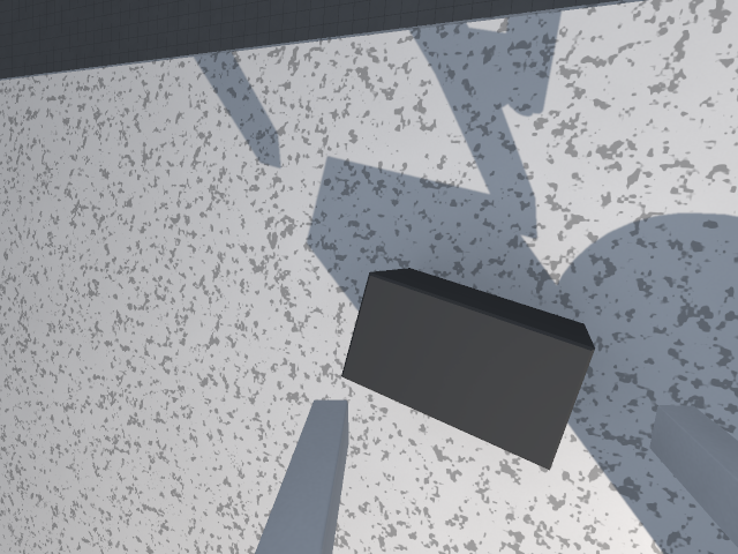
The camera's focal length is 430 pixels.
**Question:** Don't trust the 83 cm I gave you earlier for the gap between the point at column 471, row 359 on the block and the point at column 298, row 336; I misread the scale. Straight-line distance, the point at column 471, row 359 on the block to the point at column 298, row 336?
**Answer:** 9 cm

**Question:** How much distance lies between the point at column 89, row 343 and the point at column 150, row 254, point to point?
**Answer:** 7 cm

